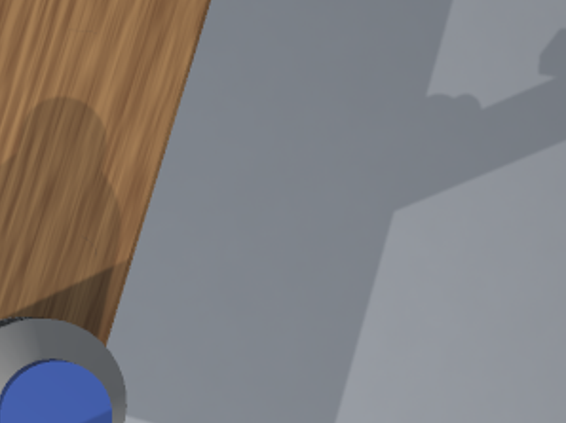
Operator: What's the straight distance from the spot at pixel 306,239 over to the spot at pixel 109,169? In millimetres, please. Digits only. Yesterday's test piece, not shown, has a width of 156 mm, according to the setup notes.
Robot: 911
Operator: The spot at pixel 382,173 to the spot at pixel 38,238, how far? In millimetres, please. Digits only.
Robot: 993
